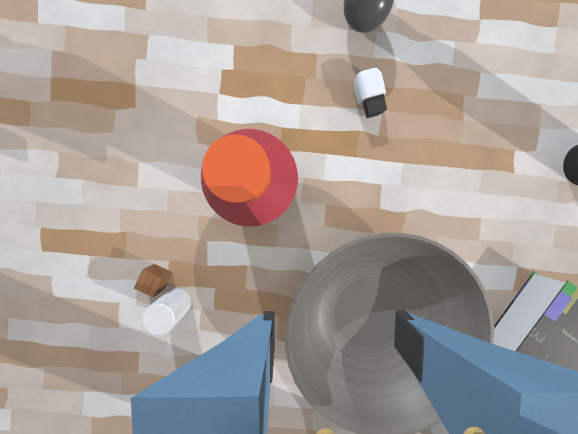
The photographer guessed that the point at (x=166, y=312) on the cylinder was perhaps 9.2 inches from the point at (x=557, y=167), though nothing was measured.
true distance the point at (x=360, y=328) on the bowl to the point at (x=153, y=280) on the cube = 8.3 inches
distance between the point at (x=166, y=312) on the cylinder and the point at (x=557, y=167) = 16.1 inches
